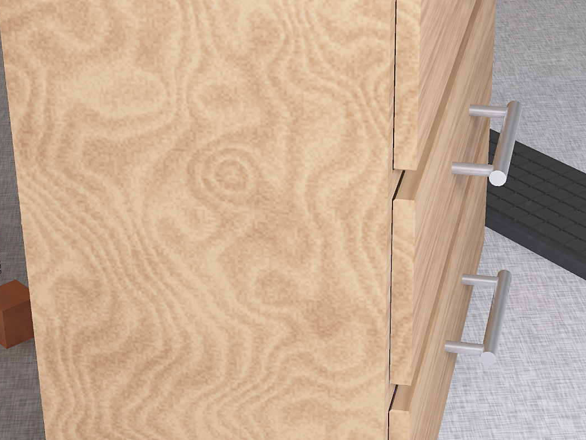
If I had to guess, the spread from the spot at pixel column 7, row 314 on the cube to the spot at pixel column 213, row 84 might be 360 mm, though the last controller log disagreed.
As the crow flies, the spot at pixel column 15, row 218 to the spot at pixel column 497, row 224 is 434 mm.
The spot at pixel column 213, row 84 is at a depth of 765 mm.
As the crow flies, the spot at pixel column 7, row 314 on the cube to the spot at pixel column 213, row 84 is 454 mm.
